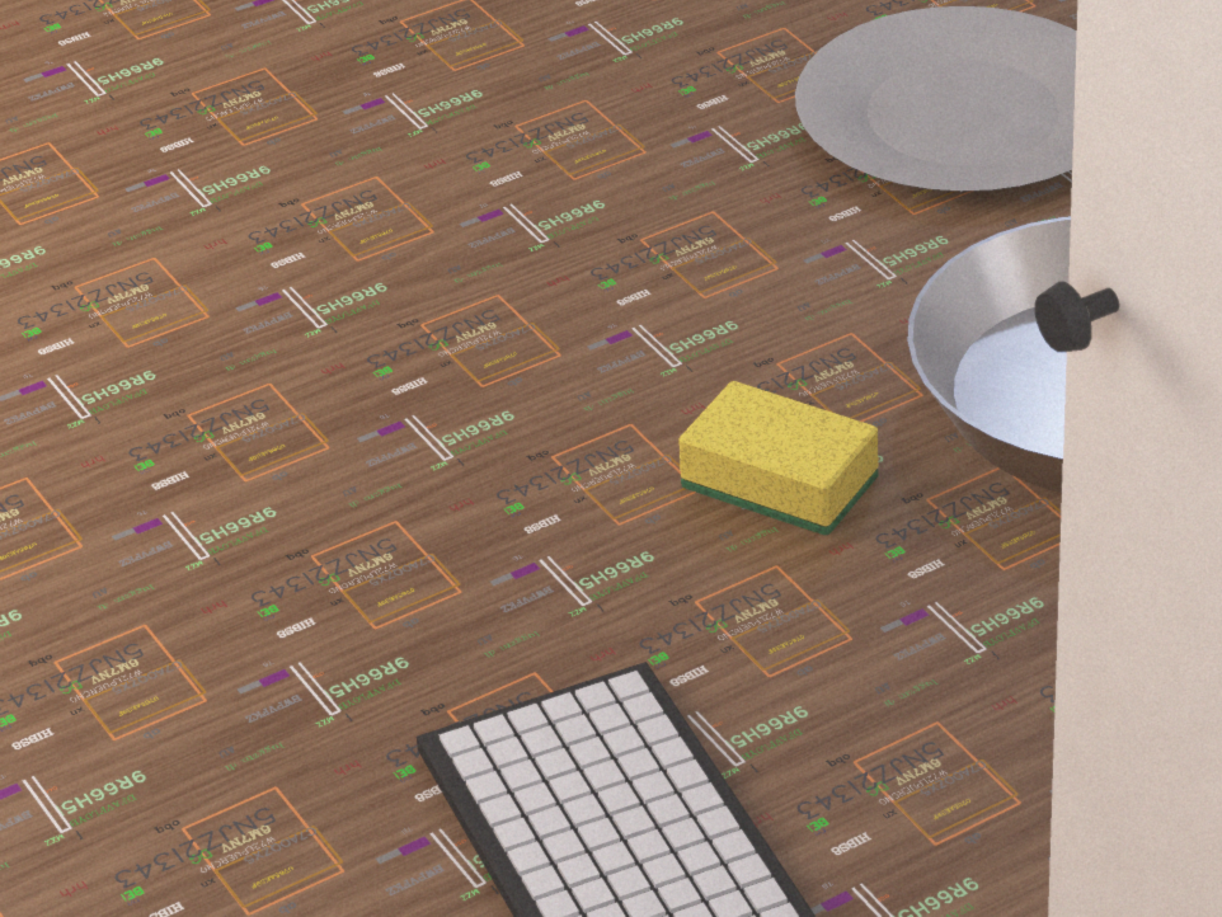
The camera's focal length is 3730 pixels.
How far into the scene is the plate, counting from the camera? about 2.42m
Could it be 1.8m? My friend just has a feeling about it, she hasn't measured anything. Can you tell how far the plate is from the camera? about 2.42m
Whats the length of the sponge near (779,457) about 0.11m
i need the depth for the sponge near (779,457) about 2.08m
